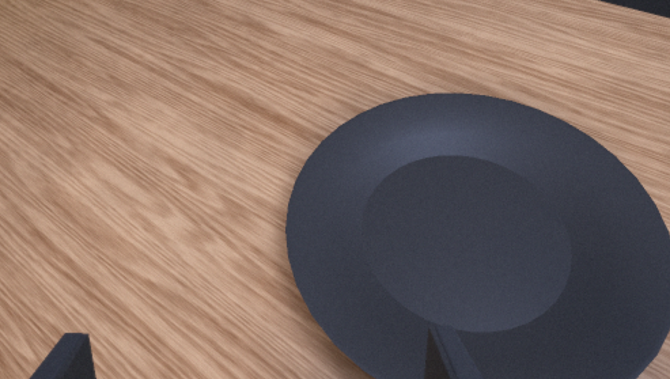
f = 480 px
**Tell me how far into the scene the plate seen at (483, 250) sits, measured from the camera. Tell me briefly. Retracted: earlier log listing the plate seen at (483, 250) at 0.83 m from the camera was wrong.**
The camera sees the plate seen at (483, 250) at a depth of 0.329 m.

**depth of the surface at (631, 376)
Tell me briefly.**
The surface at (631, 376) sits 0.263 m from the camera.

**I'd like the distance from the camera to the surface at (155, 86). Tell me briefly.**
The surface at (155, 86) is at a depth of 0.451 m.

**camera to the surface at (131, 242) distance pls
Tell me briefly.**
The distance from the camera to the surface at (131, 242) is 0.349 m.

